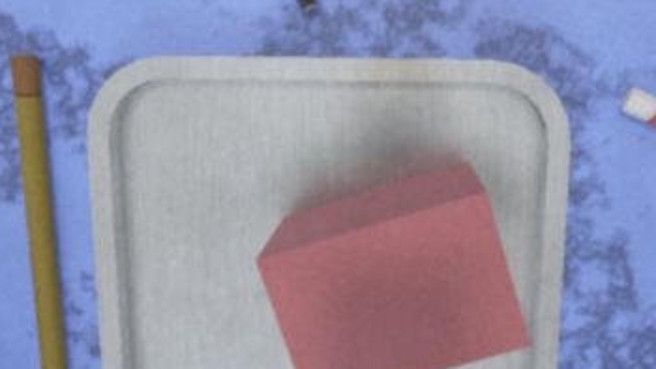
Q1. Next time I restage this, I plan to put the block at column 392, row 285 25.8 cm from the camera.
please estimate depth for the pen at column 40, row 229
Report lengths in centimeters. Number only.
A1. 23.3

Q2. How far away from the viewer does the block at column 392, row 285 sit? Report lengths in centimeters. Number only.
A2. 18.2

